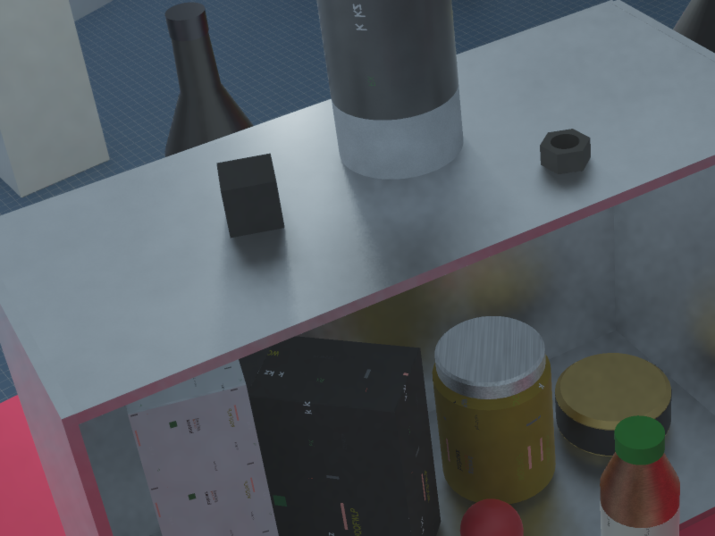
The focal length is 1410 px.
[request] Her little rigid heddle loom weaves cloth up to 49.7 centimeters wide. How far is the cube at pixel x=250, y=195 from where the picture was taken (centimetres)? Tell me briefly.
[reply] About 78.2 centimeters.
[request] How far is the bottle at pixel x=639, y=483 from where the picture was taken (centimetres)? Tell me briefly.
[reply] I'd say 85.5 centimeters.
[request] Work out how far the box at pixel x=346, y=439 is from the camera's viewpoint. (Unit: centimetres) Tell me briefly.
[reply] 88.3 centimeters from the camera.
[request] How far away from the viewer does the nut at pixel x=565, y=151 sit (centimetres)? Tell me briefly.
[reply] The depth is 80.3 centimeters.
